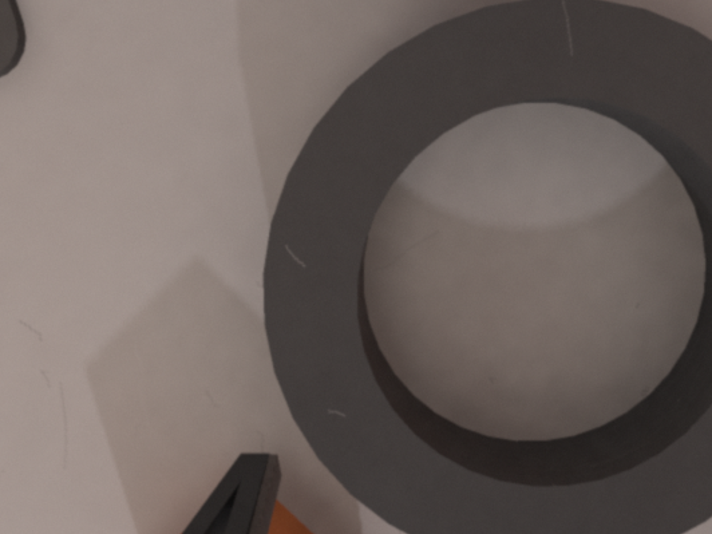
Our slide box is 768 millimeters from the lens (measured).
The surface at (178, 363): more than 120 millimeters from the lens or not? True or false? true
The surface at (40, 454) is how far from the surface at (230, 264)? A string stretched from the surface at (230, 264) to the surface at (40, 454) would measure 62 millimeters.
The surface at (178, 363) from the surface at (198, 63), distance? The segment joining the surface at (178, 363) and the surface at (198, 63) has a length of 65 millimeters.
